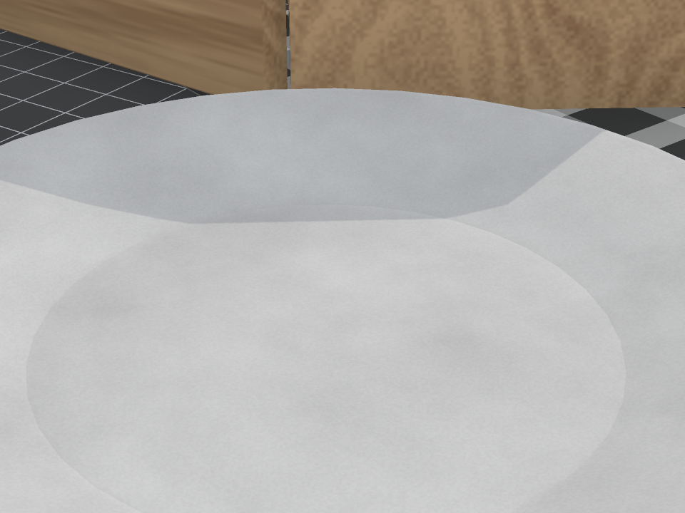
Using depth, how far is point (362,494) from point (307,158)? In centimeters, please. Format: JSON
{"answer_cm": 15.7}
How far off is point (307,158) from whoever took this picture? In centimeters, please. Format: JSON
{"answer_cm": 37.8}
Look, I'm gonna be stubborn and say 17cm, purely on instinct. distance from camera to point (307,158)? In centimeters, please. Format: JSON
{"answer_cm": 37.8}
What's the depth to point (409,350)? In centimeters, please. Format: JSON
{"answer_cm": 29.3}
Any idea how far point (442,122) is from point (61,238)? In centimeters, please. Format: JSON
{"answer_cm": 13.3}
